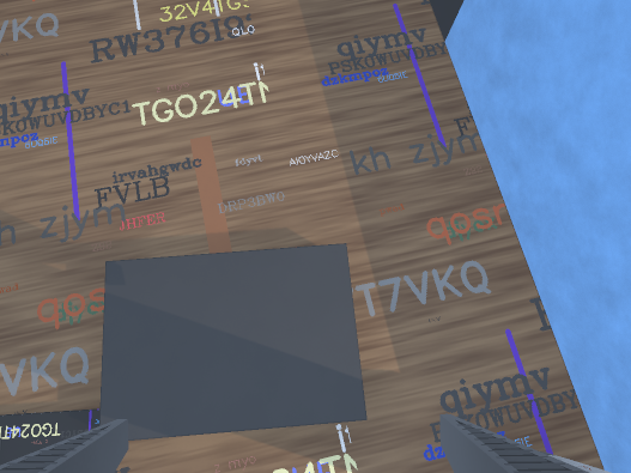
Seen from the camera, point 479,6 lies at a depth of 90.7 cm.
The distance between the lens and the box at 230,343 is 28 cm.
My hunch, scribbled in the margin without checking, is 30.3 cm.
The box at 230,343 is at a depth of 28 cm.
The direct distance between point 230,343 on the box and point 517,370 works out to 20 cm.
